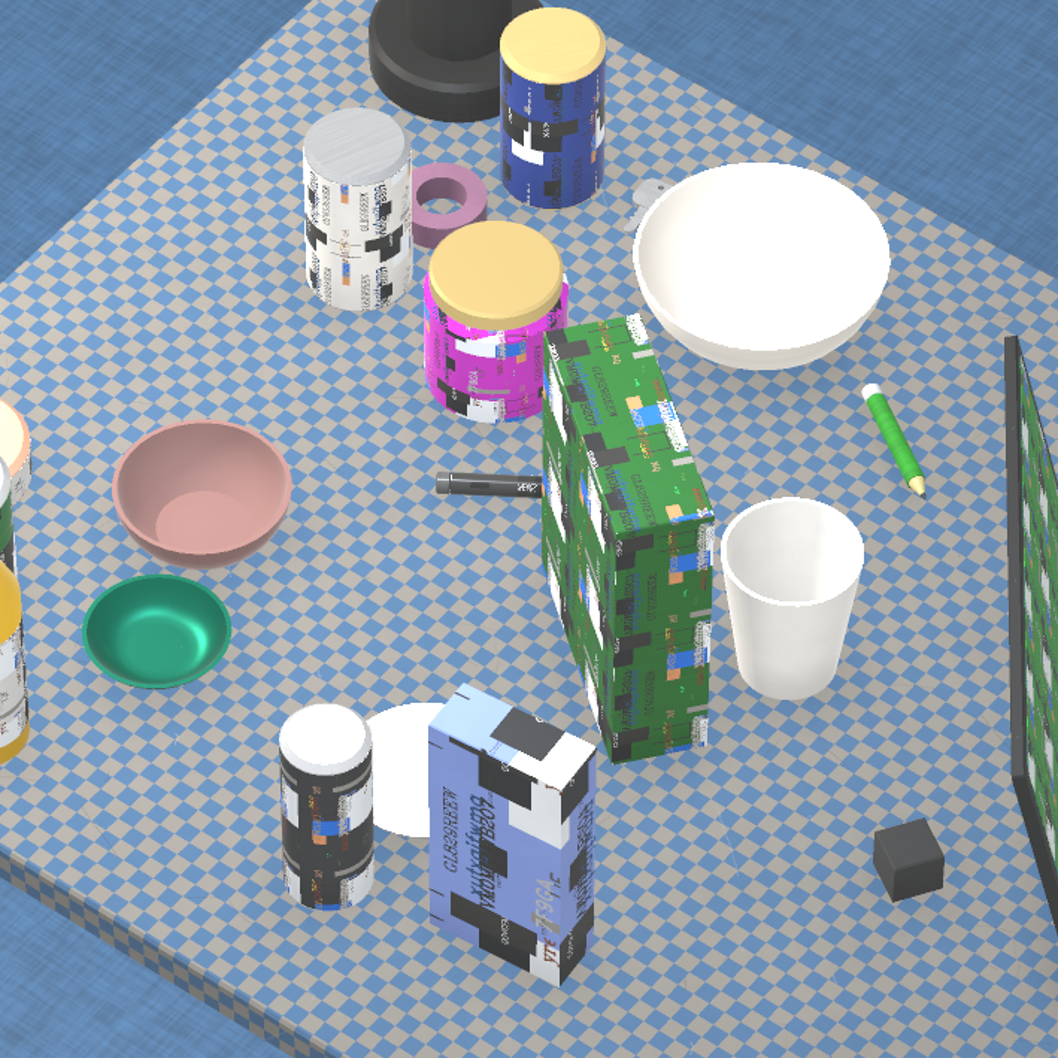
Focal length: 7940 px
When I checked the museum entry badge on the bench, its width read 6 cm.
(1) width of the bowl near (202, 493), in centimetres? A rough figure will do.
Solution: 11
